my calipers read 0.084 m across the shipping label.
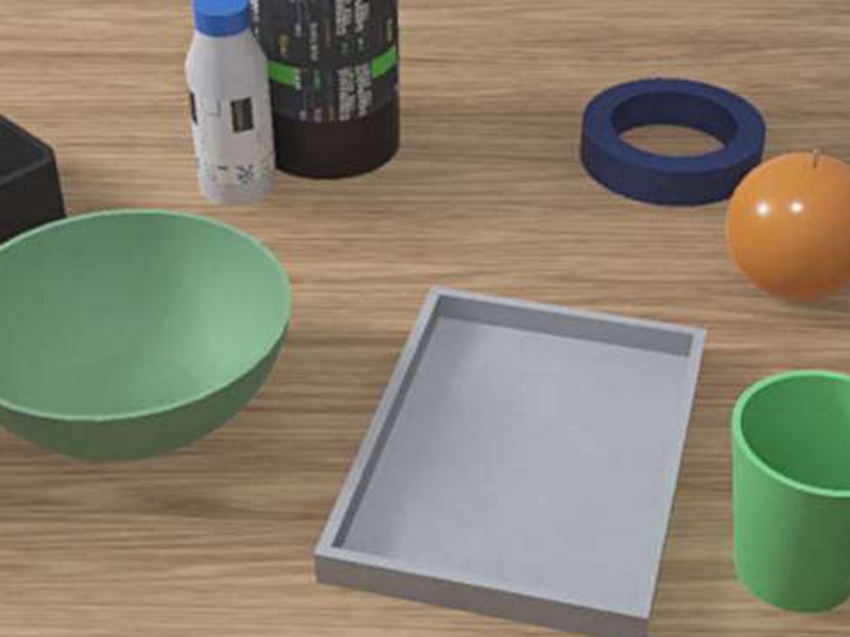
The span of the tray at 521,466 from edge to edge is 0.145 m.
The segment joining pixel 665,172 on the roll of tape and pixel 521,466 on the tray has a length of 0.244 m.
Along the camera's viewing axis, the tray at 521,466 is 0.718 m out.
